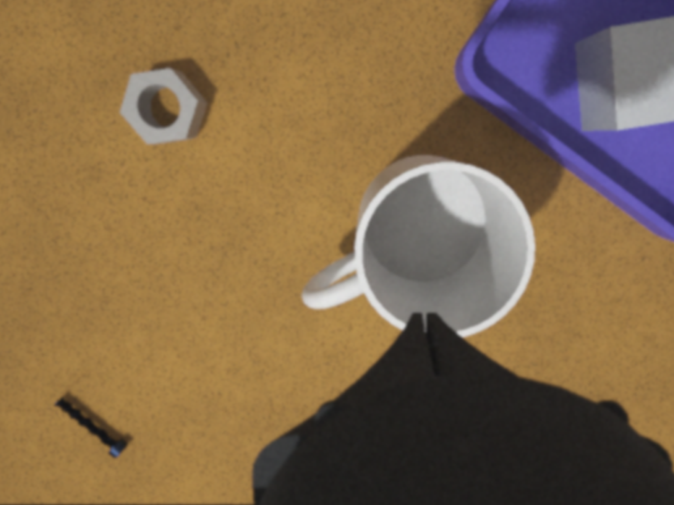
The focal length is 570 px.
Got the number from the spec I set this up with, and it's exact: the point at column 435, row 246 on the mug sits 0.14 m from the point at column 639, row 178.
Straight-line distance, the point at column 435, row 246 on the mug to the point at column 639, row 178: 0.14 m.
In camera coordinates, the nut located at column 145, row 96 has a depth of 0.36 m.
